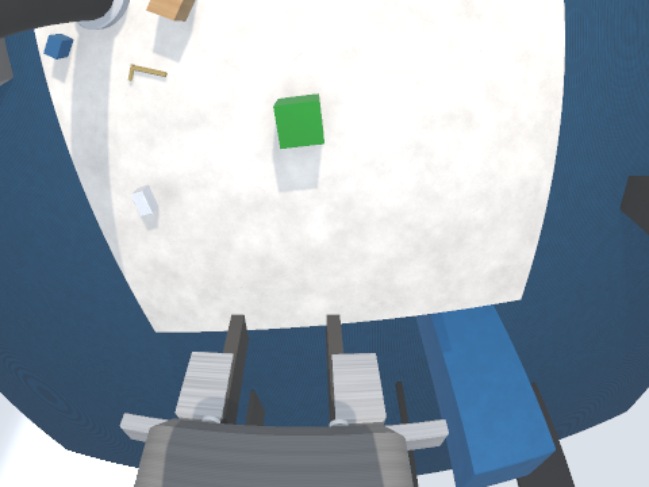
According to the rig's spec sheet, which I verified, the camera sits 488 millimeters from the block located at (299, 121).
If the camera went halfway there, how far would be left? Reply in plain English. It works out to 244 millimeters.
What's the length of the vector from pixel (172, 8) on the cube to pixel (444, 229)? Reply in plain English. It comes to 639 millimeters.
